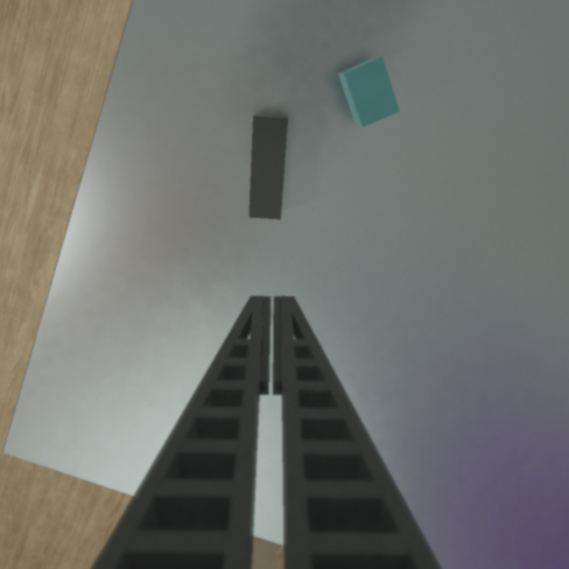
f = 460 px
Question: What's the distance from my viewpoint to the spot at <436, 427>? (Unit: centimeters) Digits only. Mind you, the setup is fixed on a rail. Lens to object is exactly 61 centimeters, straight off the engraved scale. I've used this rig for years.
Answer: 61

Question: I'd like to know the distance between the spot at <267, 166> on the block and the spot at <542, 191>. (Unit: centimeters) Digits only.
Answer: 28.8

